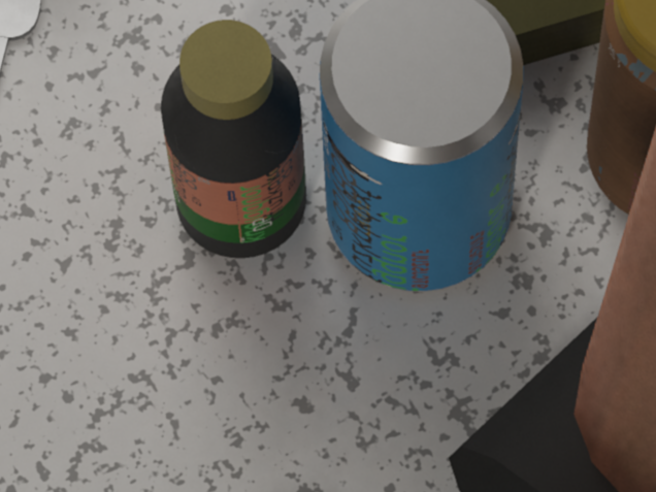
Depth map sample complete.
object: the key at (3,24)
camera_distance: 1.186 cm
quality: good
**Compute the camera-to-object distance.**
I think there's been a mix-up: it looks like 1.186 m, not 1.186 cm.

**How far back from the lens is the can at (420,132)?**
1.037 m.

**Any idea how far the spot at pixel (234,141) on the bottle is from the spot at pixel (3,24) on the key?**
0.152 m.

